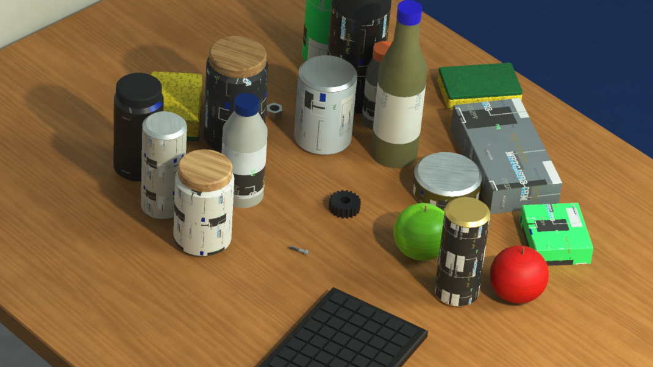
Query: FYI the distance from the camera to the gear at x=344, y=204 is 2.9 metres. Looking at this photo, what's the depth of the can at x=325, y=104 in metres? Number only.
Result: 2.93
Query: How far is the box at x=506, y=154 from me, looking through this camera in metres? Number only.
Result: 2.95
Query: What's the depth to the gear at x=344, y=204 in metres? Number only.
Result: 2.9
